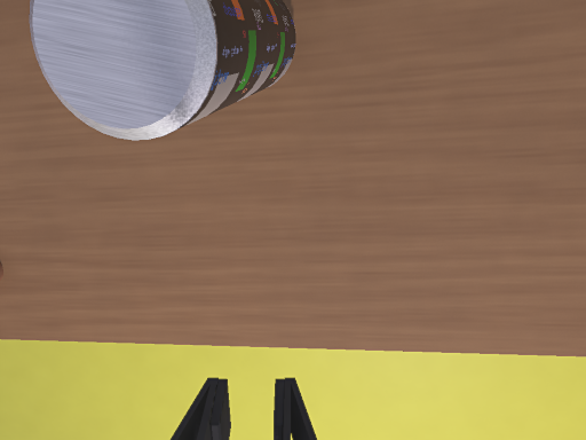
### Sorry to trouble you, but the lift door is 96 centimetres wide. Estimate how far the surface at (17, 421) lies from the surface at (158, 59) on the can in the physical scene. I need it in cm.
158.6

